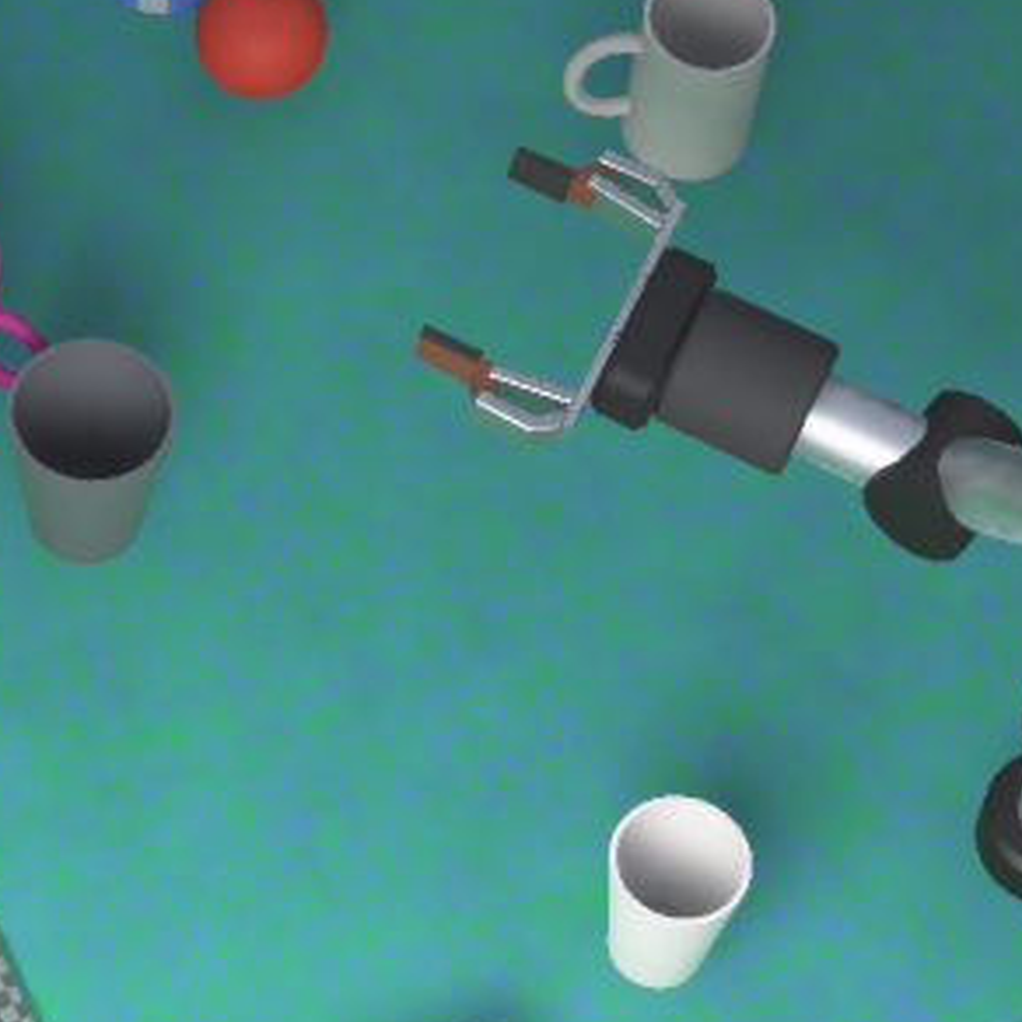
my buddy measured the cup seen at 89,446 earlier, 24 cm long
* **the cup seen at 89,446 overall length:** 24 cm
